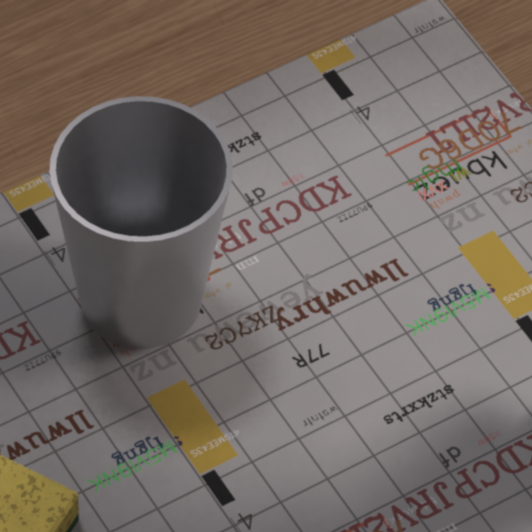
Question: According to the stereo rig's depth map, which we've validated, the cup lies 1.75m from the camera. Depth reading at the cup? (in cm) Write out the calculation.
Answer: Distance ≈ 175.0 cm, as given
Answer: 175.0 cm
